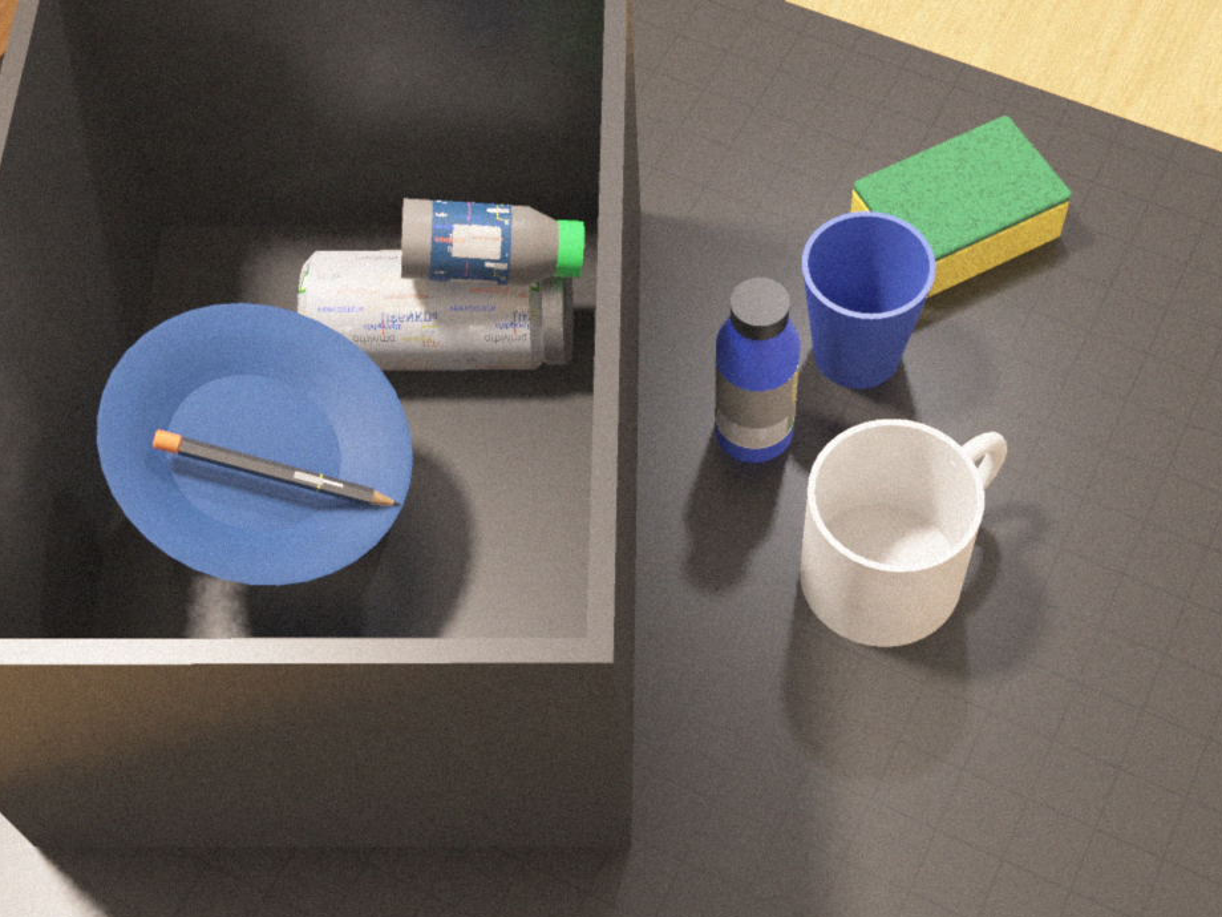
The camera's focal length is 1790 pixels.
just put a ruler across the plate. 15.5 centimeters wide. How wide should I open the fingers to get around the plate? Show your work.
Actual size = 15.5 cm (as stated)
No estimate is needed, so the answer is 15.5 cm.
